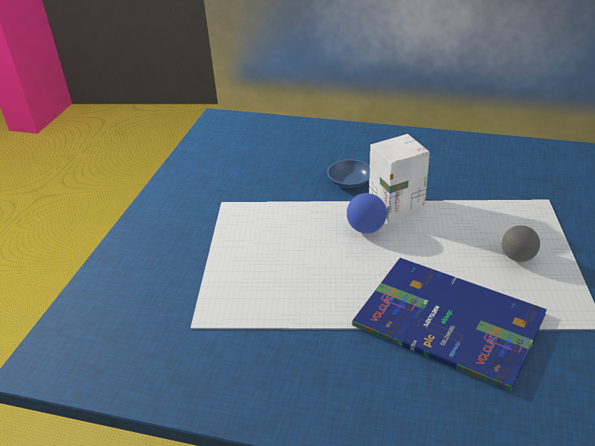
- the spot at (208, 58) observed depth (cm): 337.6
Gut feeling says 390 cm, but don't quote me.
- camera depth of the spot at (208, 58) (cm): 337.6
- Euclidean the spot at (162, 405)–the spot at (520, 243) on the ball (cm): 56.4
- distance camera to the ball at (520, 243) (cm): 96.4
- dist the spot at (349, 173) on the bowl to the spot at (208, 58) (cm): 235.9
